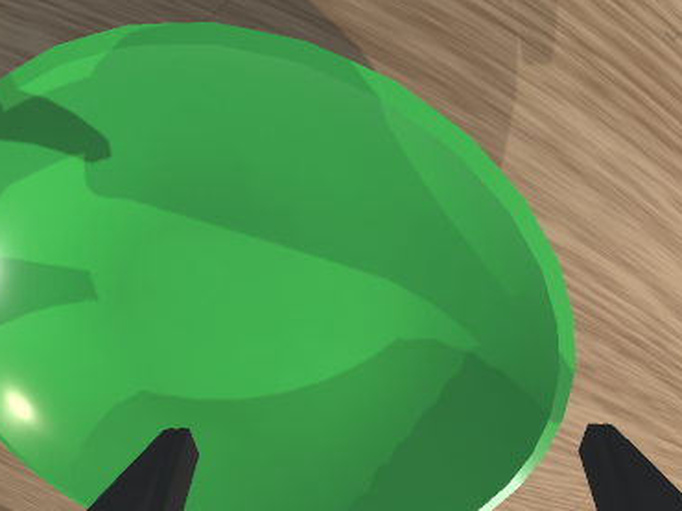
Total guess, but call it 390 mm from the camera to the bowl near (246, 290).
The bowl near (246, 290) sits 117 mm from the camera.
